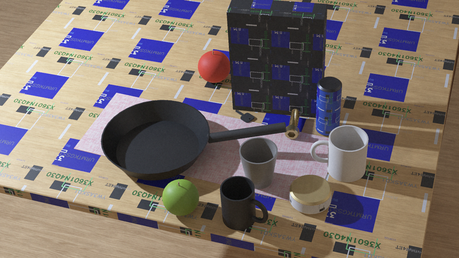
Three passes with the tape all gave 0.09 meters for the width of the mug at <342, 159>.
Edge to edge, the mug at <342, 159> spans 0.09 meters.
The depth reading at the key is 1.35 meters.
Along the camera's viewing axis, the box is 1.26 meters out.
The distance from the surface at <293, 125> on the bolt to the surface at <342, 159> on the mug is 0.14 meters.
